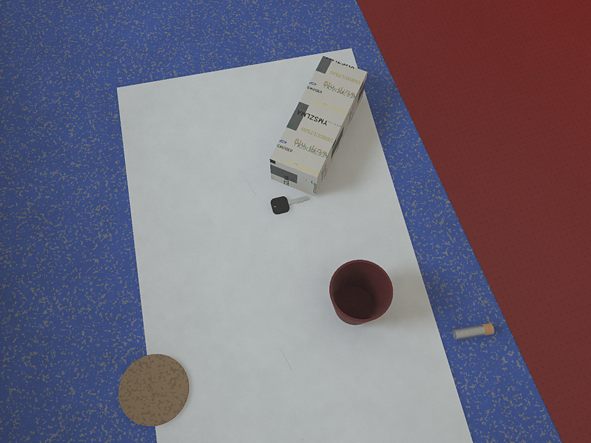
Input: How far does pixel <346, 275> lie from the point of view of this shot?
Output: ~69.4 centimeters
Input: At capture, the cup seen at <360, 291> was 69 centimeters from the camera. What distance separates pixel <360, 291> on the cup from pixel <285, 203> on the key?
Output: ~15.1 centimeters
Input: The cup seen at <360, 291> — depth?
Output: 69 centimeters
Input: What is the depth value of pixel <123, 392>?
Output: ~64.3 centimeters
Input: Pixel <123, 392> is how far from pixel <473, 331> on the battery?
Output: ~41.7 centimeters
